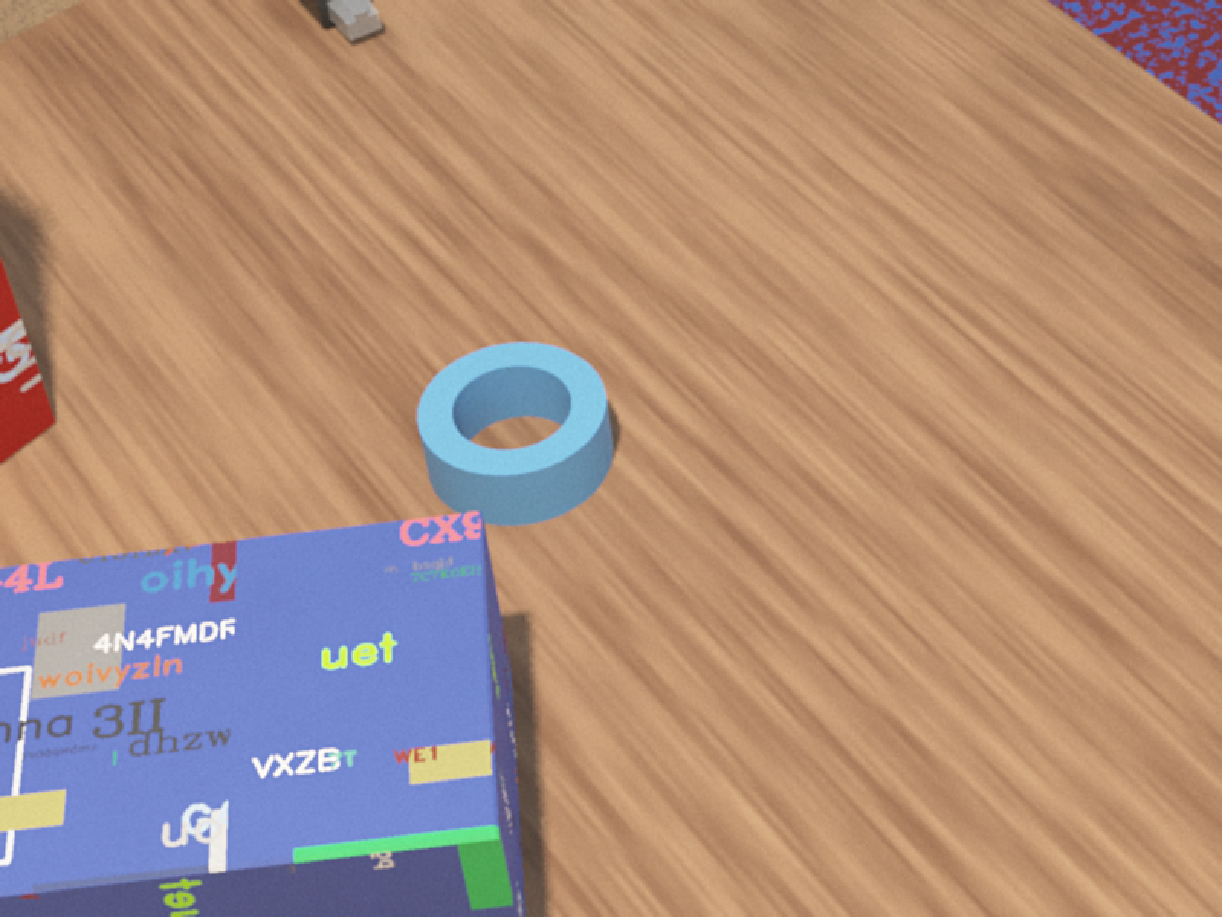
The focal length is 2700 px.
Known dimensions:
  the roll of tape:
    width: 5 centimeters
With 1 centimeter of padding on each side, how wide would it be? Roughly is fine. 7 centimeters
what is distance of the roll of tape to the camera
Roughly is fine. 71 centimeters
